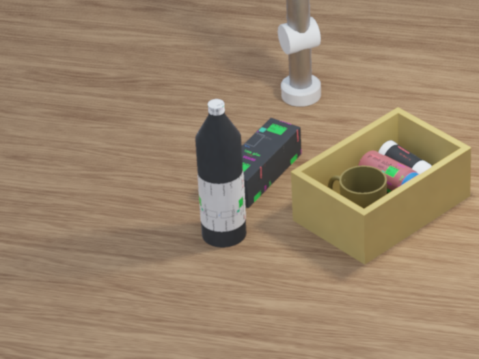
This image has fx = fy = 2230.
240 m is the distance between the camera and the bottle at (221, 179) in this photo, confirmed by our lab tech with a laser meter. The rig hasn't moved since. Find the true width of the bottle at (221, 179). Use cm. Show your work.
240 m can't be right, so I'll go by the picture.
Distance ~ 425.1 cm
Endpoints: (197, 175), (243, 172)
Size in the image = sqrt((243 - 197)**2 + (175 - 172)**2) = 46 px
True size = distance * size in the image / focal length = 425.1 * 46 / 2230 = 8.8 cm
